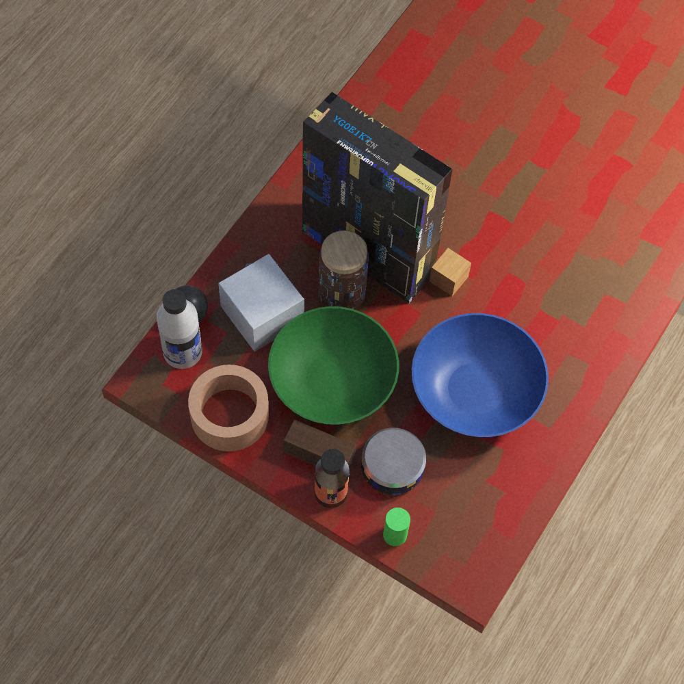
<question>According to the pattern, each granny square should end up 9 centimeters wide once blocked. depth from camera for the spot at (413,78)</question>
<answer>~217 centimeters</answer>
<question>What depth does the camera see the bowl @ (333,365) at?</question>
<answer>~194 centimeters</answer>
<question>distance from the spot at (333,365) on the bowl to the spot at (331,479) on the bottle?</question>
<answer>~22 centimeters</answer>
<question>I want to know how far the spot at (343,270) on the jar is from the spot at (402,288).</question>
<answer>~13 centimeters</answer>
